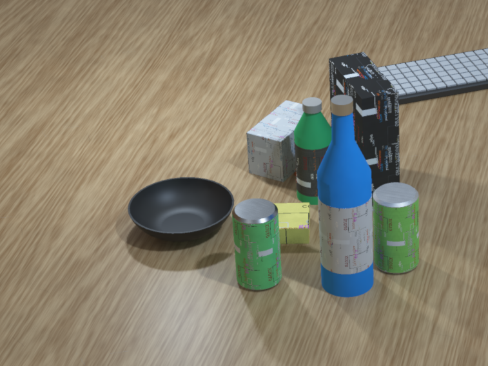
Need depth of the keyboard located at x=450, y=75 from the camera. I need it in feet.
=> Roughly 9.2 ft.
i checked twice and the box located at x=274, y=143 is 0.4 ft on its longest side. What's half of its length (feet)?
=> That comes to 0.2 ft.
